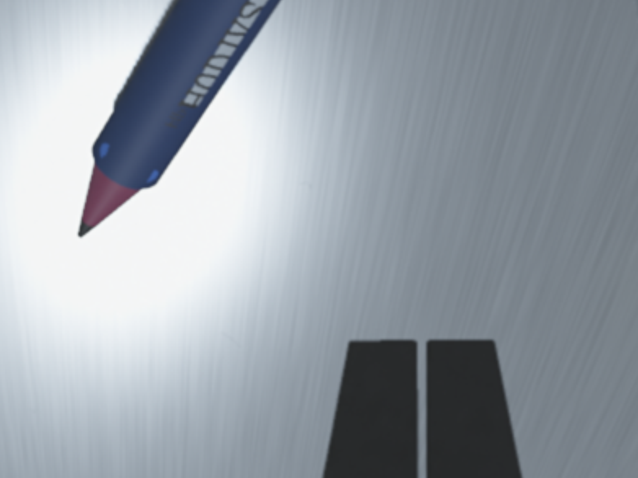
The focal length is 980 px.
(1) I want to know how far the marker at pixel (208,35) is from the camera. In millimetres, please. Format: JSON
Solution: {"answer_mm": 191}
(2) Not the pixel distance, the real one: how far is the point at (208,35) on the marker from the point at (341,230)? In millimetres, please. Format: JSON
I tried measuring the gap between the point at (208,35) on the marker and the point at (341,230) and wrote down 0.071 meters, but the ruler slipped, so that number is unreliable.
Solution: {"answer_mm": 65}
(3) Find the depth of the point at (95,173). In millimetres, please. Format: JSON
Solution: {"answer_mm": 219}
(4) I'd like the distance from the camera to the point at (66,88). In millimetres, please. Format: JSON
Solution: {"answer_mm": 221}
